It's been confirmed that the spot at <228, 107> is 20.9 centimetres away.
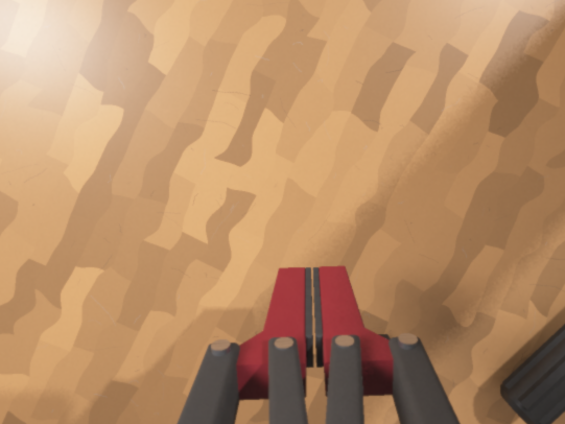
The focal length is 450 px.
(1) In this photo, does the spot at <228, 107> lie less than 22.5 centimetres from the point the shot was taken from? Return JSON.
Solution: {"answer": true}
